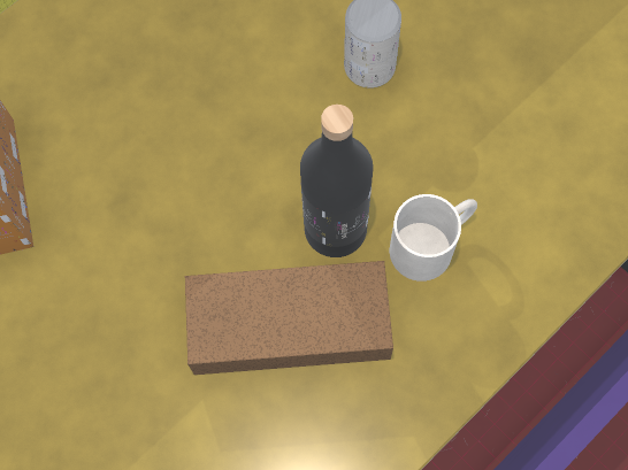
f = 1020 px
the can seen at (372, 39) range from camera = 1179 mm
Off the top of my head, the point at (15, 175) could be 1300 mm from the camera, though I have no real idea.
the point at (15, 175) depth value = 1218 mm
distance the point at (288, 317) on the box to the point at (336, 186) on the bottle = 184 mm
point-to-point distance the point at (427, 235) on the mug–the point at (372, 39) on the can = 241 mm
